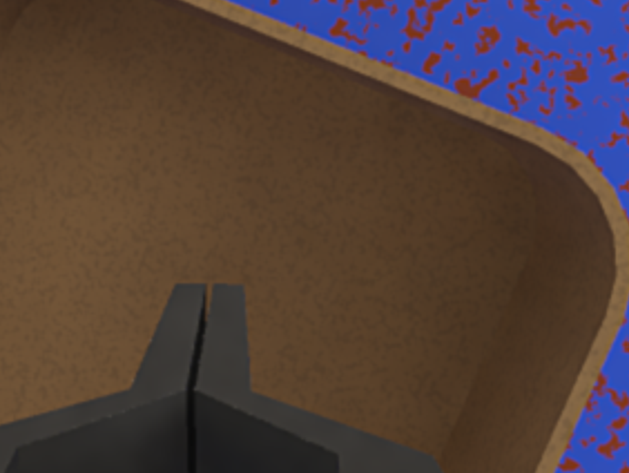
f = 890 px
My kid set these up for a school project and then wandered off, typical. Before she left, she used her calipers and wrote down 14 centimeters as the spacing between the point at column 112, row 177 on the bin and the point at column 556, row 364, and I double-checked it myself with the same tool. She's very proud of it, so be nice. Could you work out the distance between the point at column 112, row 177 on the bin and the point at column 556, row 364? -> 14 centimeters
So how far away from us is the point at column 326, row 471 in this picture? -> around 9.1 centimeters
